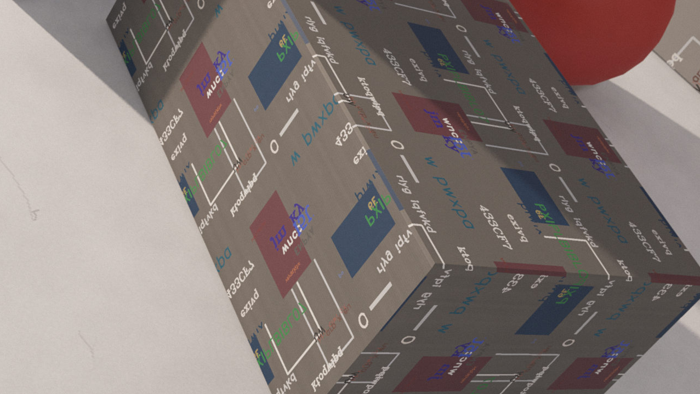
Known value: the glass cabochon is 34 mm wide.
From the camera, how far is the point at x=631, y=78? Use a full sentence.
The camera depth at the point at x=631, y=78 is 616 mm.
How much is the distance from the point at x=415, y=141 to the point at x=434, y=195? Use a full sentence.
The segment joining the point at x=415, y=141 and the point at x=434, y=195 has a length of 19 mm.
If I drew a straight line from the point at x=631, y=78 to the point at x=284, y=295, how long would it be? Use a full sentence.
The direct distance between the point at x=631, y=78 and the point at x=284, y=295 works out to 331 mm.
